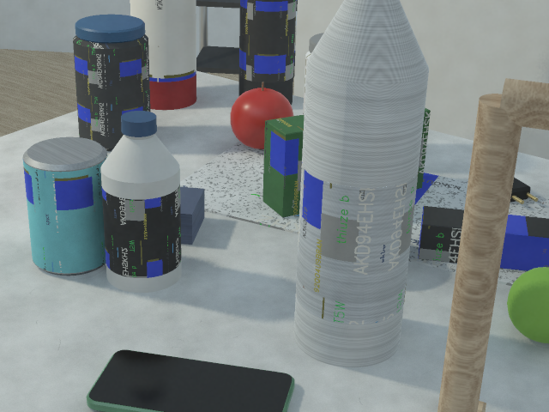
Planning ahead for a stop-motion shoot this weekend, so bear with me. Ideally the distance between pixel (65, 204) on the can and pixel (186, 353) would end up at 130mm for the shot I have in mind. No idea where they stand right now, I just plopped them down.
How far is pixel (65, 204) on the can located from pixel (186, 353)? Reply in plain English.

178mm

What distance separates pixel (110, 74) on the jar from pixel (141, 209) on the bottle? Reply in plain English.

I get 333mm.

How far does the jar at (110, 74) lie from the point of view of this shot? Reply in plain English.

Its depth is about 1058mm.

